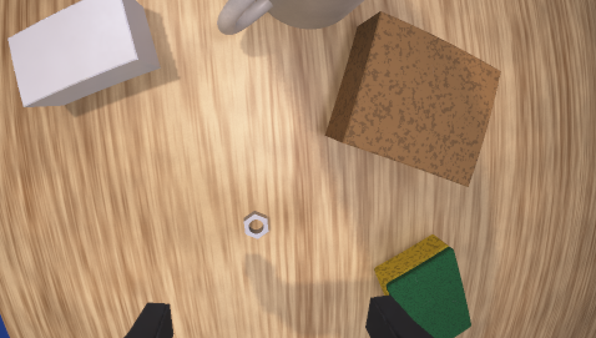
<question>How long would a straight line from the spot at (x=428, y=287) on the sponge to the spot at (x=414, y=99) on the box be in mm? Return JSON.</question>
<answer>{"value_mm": 137}</answer>
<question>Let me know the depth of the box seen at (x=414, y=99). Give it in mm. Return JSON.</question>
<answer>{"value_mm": 199}</answer>
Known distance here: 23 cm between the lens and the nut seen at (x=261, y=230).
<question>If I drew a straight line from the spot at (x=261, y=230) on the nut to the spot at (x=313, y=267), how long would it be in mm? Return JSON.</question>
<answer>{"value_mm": 50}</answer>
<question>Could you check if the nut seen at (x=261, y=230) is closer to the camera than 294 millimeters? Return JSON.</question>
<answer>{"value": true}</answer>
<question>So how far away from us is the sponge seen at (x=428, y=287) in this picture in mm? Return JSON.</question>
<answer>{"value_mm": 228}</answer>
